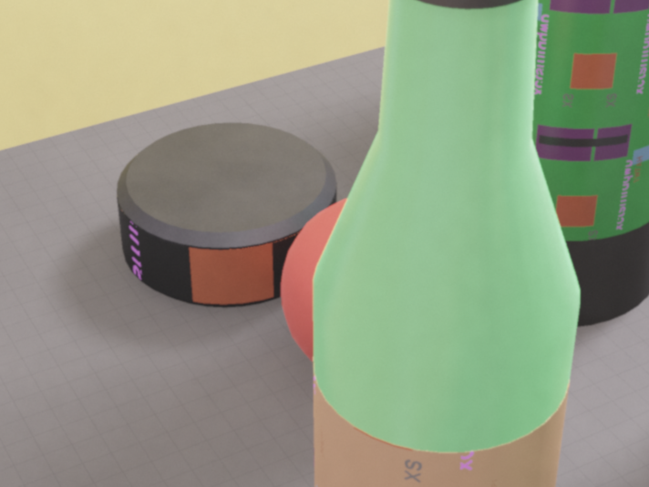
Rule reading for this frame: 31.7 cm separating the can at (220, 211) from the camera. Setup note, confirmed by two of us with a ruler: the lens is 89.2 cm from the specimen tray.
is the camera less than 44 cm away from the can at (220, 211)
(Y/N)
Y
